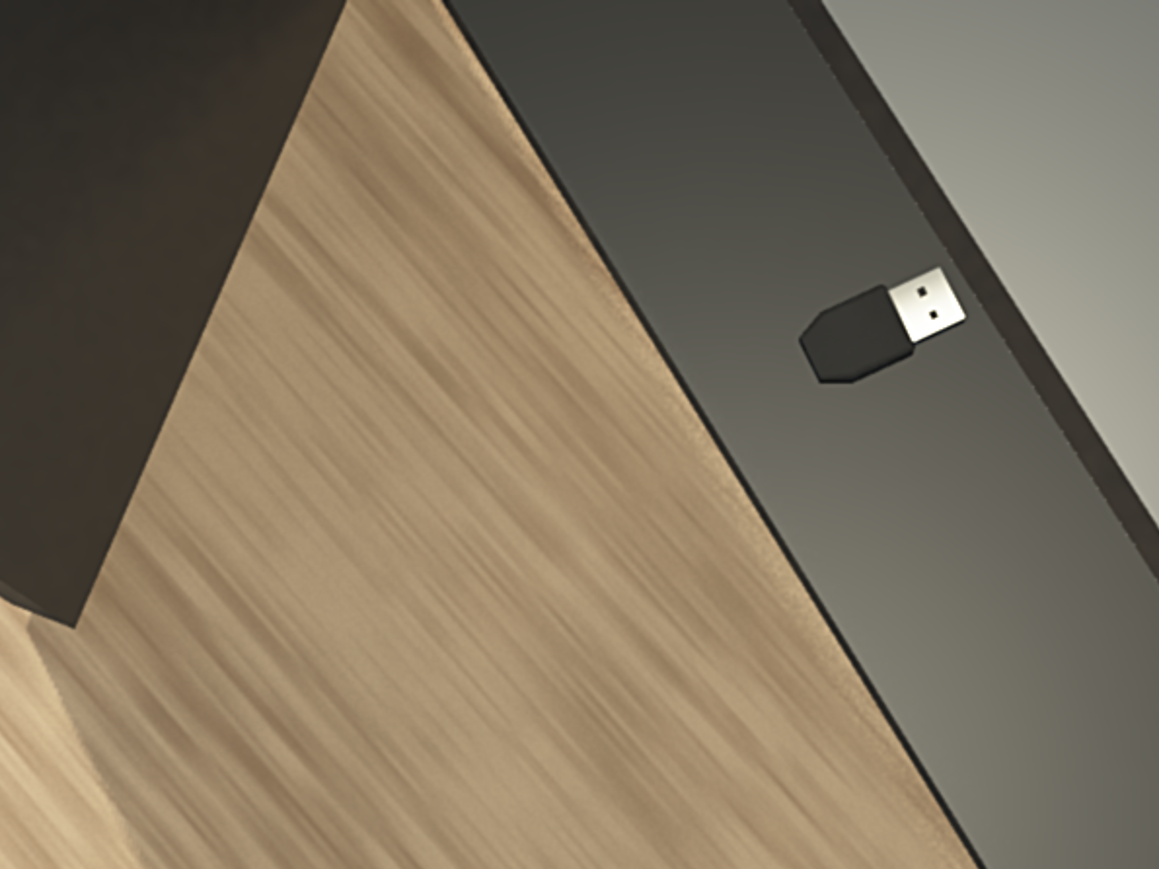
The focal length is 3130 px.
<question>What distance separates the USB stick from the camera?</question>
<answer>Roughly 24.8in.</answer>
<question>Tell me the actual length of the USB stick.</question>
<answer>Estimated 1.3in.</answer>
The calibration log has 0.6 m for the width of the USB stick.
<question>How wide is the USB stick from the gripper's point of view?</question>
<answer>I think there's been a mix-up: it looks like 0.6in, not 0.6 m.</answer>
